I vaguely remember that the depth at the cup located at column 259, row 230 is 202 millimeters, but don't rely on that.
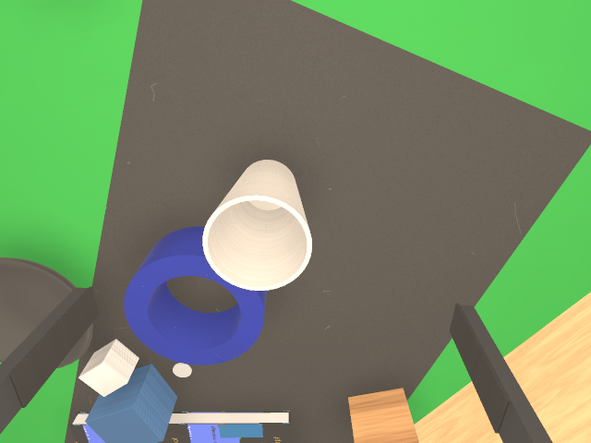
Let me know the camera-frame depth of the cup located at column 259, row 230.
300 millimeters

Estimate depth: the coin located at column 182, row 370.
411 millimeters

